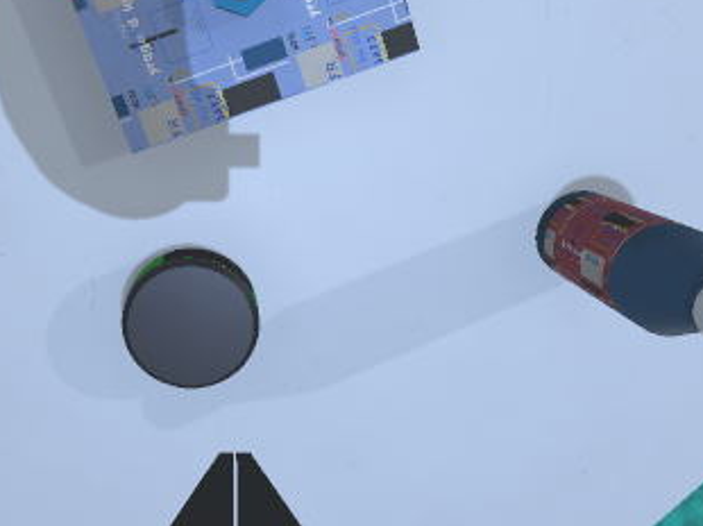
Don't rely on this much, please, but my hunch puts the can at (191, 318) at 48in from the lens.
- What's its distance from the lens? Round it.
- 18in
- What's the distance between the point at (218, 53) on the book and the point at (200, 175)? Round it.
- 3in
